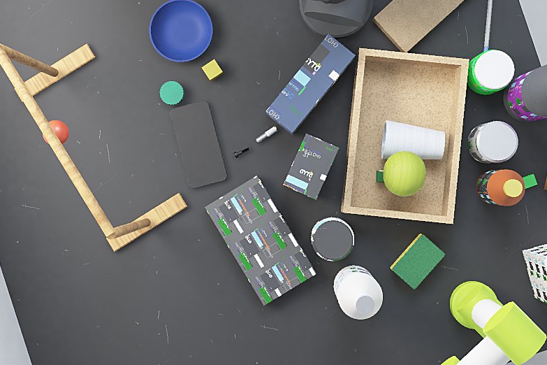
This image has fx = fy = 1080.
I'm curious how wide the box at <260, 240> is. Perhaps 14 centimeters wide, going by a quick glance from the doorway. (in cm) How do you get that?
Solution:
Distance from the camera ≈ 199.1 cm
Endpoints: (234, 256), (286, 224)
Apparent size = √((286 - 234)² + (256 - 224)²) = 61 px
True size = distance from the camera × apparent size / focal length = 199.1 × 61 / 1080 = 11.2 cm
